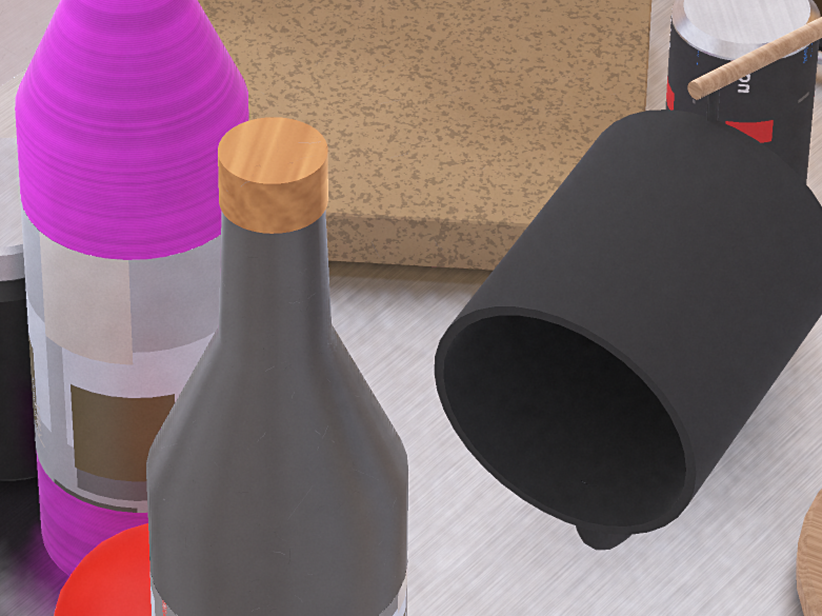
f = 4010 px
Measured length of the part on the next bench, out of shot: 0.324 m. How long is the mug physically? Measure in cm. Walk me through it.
Distance from the camera ≈ 110.7 cm
Opposite edges: (511, 491), (768, 148)
Span in the image = sqrt((768 - 511)^2 + (491 - 148)^2) = 429 px
Real span = distance from the camera * span in the image / focal length = 110.7 * 429 / 4010 = 11.8 cm
